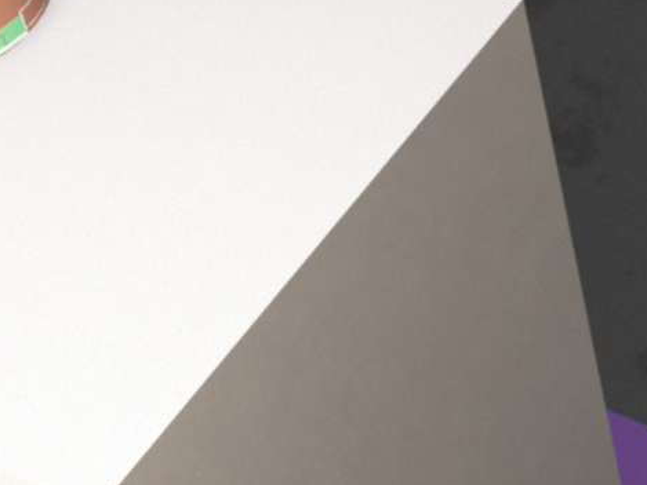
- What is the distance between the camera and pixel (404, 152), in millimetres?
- 957 millimetres
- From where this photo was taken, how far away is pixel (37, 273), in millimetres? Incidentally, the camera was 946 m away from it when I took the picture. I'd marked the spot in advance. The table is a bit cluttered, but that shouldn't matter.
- Roughly 946 millimetres. The 946 m figure must have the wrong number or unit.
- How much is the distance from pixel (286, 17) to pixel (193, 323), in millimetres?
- 143 millimetres
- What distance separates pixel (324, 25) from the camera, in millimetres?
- 1004 millimetres
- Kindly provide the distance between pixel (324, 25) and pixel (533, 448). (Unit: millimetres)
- 191 millimetres
